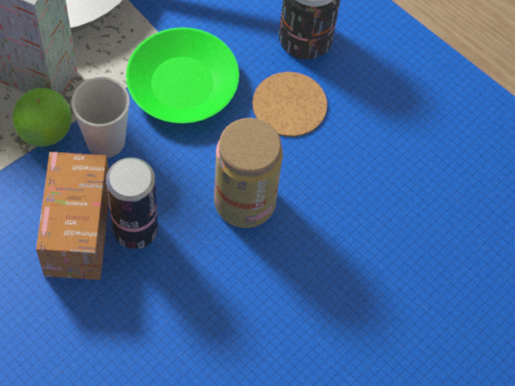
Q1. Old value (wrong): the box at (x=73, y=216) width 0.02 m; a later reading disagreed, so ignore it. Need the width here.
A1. Around 0.08 m.

